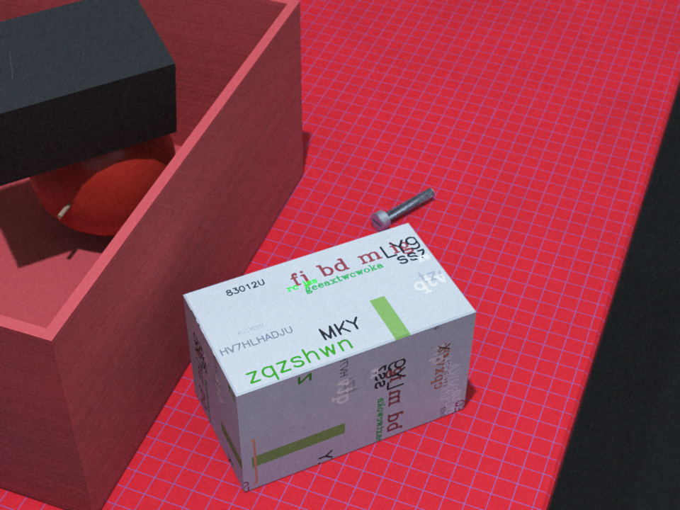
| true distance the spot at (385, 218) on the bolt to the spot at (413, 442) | 15 cm |
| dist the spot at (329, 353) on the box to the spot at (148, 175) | 17 cm |
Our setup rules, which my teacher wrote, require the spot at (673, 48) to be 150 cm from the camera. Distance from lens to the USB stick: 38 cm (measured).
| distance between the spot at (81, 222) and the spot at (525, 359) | 25 cm |
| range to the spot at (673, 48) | 81 cm |
